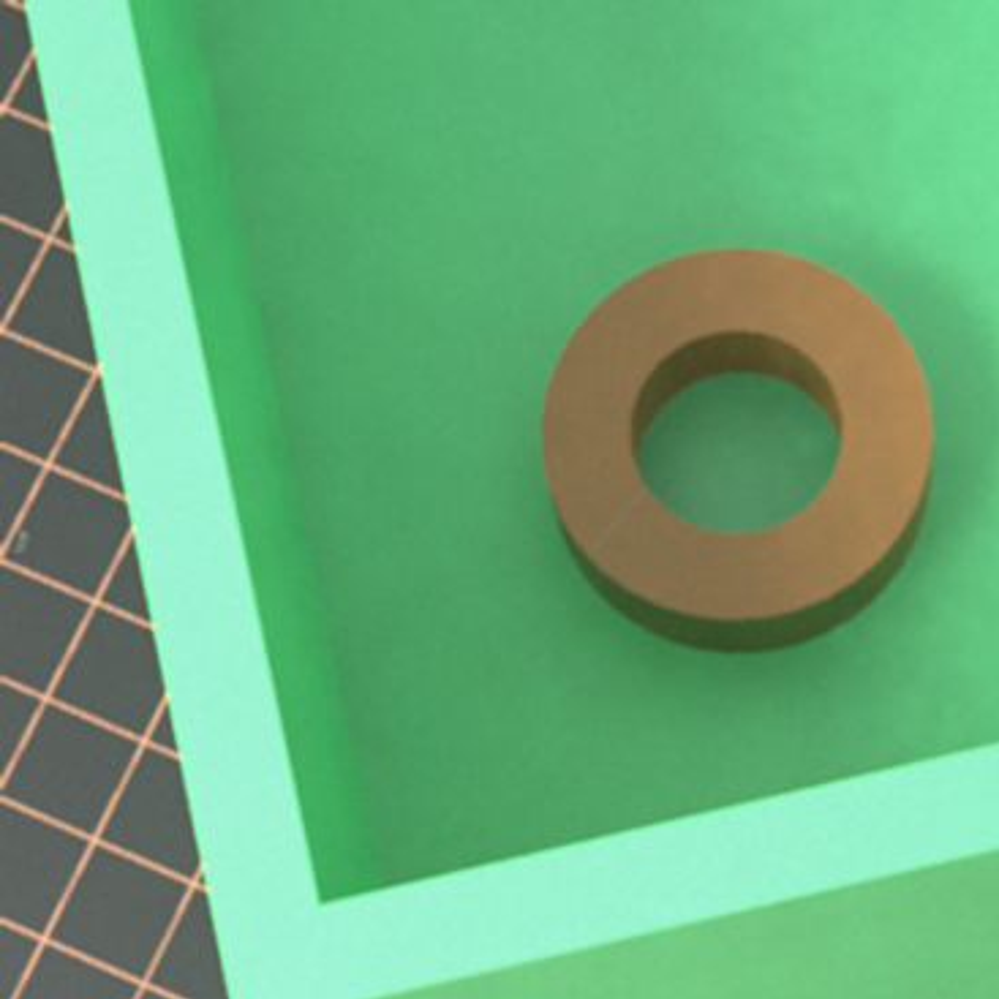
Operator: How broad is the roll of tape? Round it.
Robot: 2in
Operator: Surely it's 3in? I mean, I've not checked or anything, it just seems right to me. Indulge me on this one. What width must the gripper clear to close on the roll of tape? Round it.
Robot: Just about 2in.
